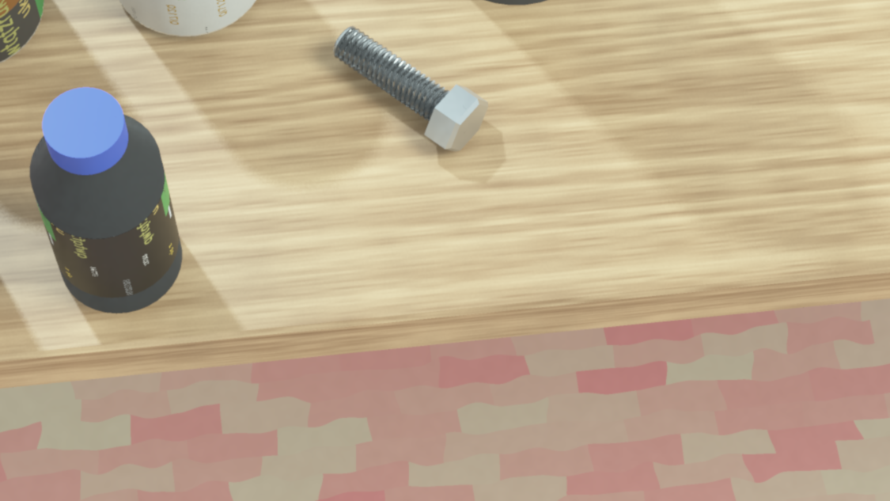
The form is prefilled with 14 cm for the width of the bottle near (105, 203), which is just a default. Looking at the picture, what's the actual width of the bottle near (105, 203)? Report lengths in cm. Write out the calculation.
Distance: about 92.5 cm
Edges: (41, 215), (167, 184)
Span in pixels = sqrt((167 - 41)^2 + (215 - 184)^2) = 130 px
Focal length: about 2420 px
Actual span = distance * span in pixels / focal length = 92.5 * 130 / 2420 = 5.0 cm
